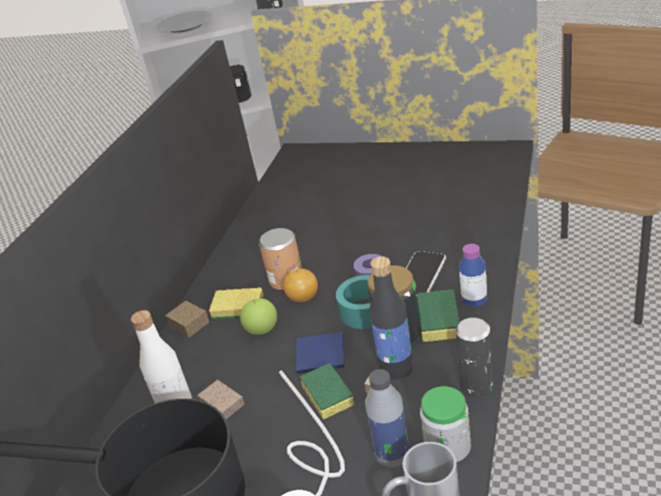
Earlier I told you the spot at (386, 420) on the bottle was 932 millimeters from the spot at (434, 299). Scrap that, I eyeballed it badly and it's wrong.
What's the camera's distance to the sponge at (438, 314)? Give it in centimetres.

approximately 138.4 centimeters

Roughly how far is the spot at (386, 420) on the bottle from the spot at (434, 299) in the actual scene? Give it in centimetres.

approximately 37.3 centimeters

